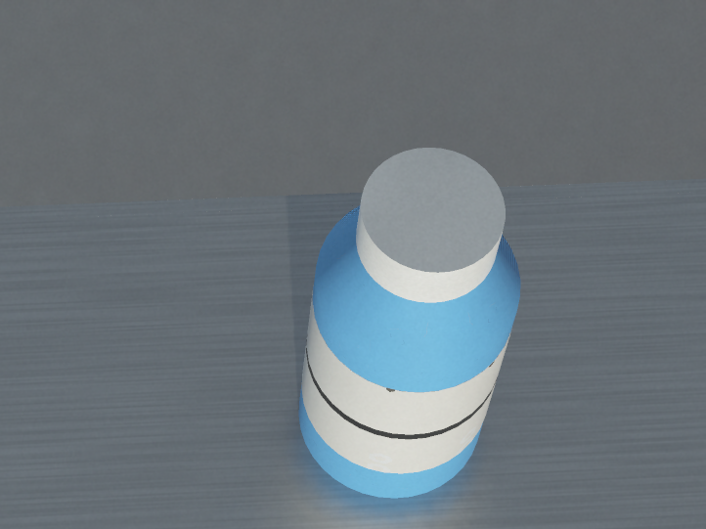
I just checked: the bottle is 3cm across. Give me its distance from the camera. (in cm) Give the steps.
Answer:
Actual span = 3.0 cm, as given
Edges: (312, 298), (505, 346)
Span in pixels = sqrt((505 - 312)**2 + (346 - 298)**2) = 199 px
Focal length ~ 2180 px
Distance = focal length * actual span / span in pixels = 2180 * 3.0 / 199 = 32.9 cm
